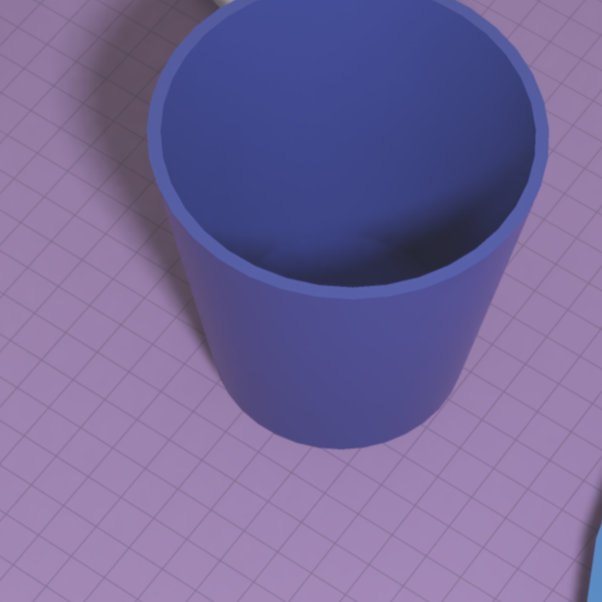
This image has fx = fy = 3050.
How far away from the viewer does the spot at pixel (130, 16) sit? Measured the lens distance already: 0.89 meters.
0.89 meters.
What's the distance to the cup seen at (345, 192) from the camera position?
~0.831 meters.
